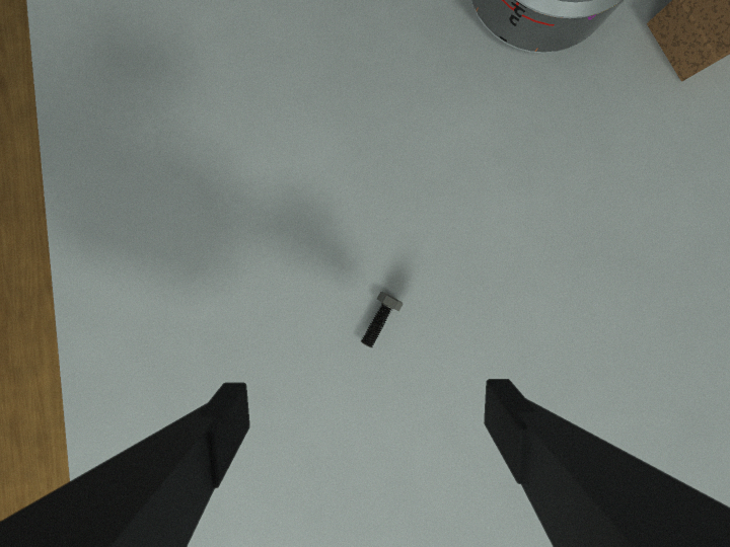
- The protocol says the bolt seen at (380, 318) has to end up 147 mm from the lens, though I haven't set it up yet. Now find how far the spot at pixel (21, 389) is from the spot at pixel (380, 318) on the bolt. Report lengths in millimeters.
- 1144 mm
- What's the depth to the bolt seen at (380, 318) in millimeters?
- 189 mm
